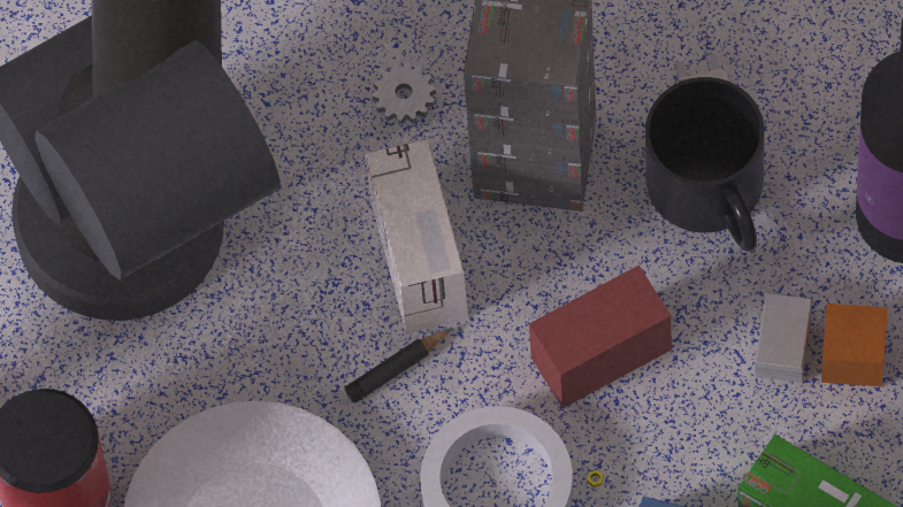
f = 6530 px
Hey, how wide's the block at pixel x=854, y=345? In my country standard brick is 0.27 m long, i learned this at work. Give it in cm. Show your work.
Distance from the camera: about 440.1 cm
Edge pixels: (823, 342), (884, 347)
Size in pixels = sqrt((884 - 823)^2 + (347 - 342)^2) = 61 px
Actual size = distance from the camera * size in pixels / focal length = 440.1 * 61 / 6530 = 4.1 cm
